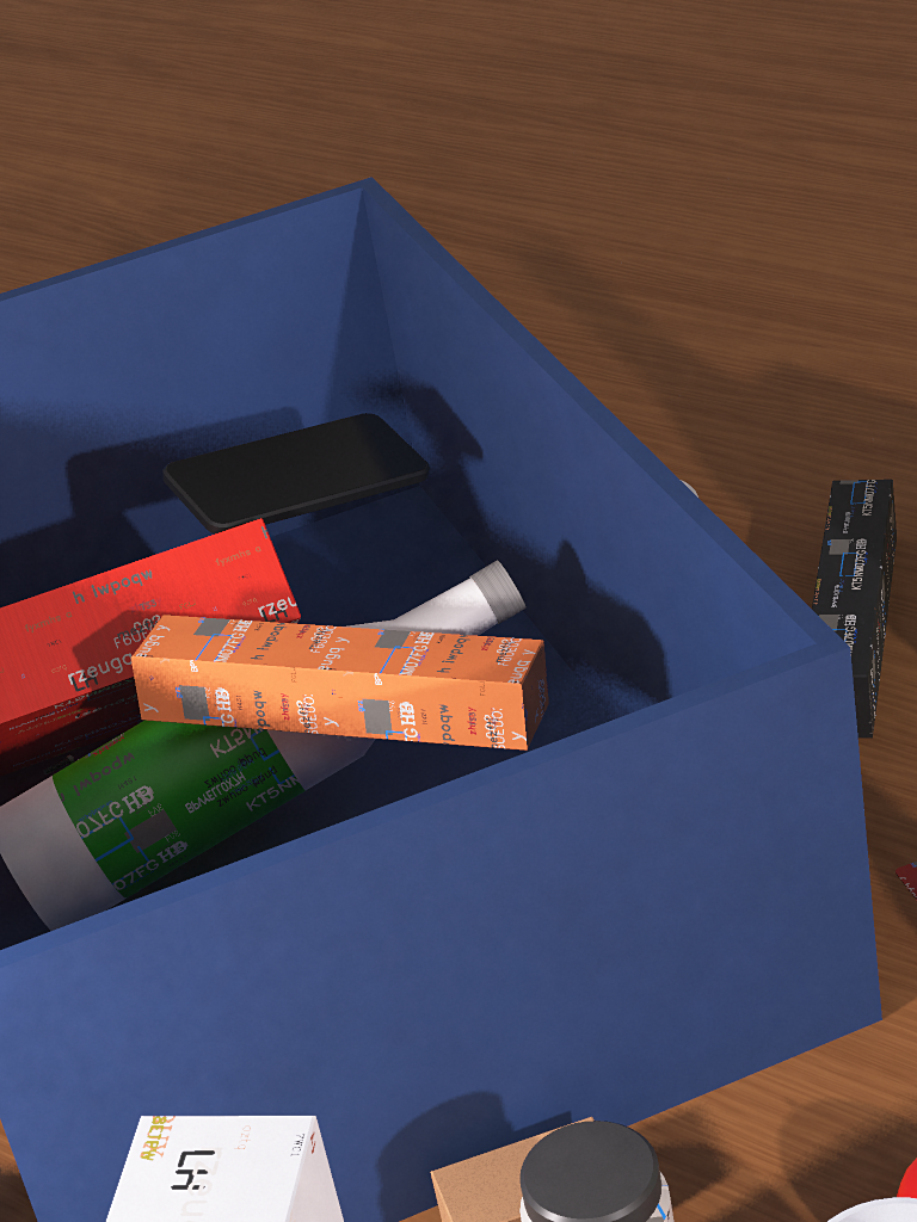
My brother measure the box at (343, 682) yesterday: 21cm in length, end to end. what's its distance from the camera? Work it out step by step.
Actual size = 21.0 cm (given)
Opposite edges: (133, 668), (546, 695)
Size in pixels = √((546 − 133)² + (695 − 668)²) = 414 px
Focal length ≈ 2520 px
Depth = focal length × actual size / size in pixels = 2520 × 21.0 / 414 = 127.8 cm
